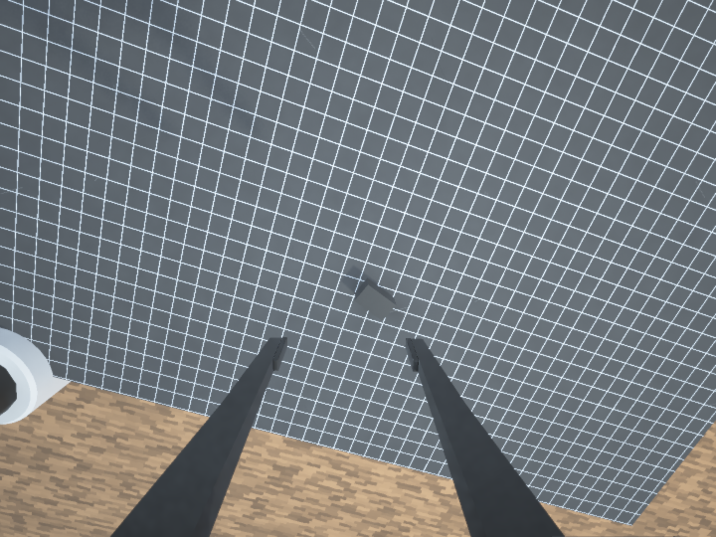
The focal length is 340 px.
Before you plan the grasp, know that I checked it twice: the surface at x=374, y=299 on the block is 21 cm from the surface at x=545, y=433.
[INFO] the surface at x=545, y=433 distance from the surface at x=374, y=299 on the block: 21 cm.
